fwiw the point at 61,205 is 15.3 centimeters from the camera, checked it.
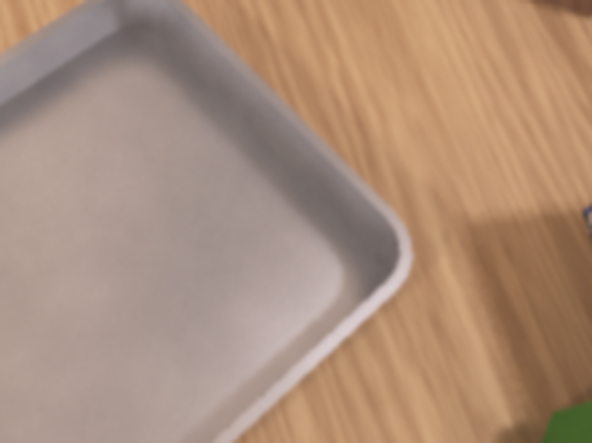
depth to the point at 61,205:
15.3 centimeters
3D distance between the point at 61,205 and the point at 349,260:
6 centimeters
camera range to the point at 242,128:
17.1 centimeters
